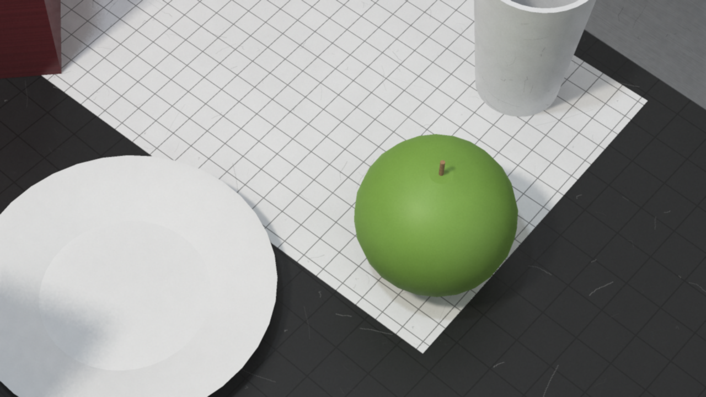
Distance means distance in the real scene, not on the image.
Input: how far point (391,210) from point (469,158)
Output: About 48 mm apart.
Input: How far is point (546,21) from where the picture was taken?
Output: Point (546,21) sits about 753 mm away.
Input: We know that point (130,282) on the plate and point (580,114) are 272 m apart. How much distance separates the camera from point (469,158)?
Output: 732 mm from the camera.
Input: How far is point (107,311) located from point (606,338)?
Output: About 259 mm.
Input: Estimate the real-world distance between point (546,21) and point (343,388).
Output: Straight line: 214 mm.
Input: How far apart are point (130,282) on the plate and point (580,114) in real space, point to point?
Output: That 272 m doesn't fit this picture. I'd estimate 272 mm.
